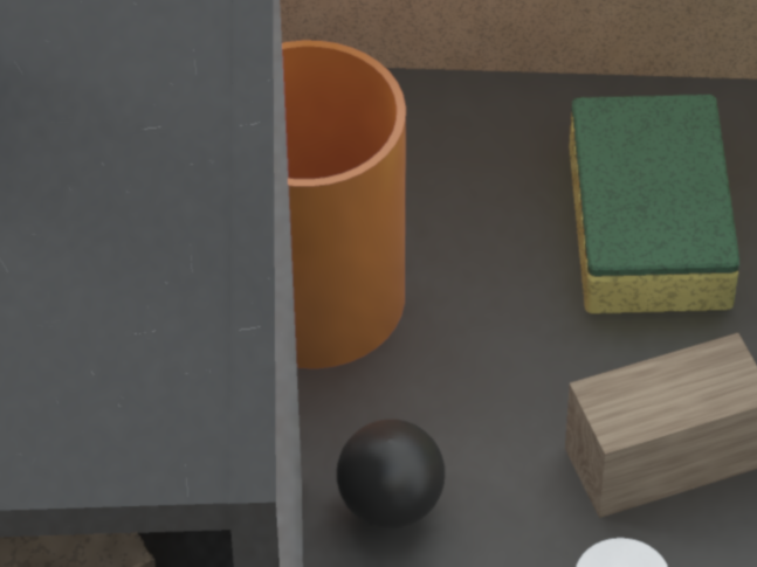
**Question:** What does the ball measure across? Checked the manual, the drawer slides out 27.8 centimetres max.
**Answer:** 3.8 centimetres

